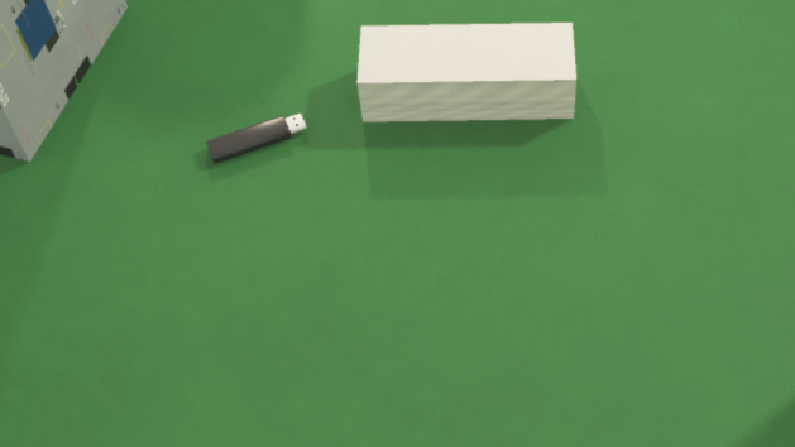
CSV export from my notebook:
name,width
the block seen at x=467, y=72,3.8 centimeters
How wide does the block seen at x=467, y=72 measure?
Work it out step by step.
Actual size = 3.8 cm (given)
So the width is 3.8 cm.
